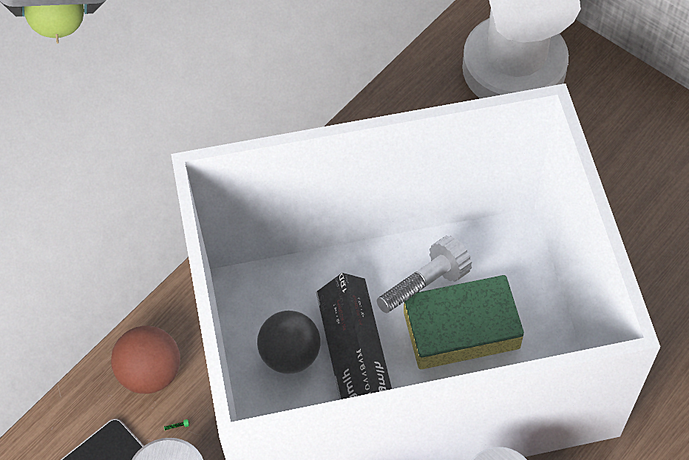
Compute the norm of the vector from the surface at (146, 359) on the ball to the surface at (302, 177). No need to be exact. 25 centimetres.
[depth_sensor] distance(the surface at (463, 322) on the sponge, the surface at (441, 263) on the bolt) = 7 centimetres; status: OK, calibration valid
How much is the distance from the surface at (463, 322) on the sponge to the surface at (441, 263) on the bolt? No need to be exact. 7 centimetres.
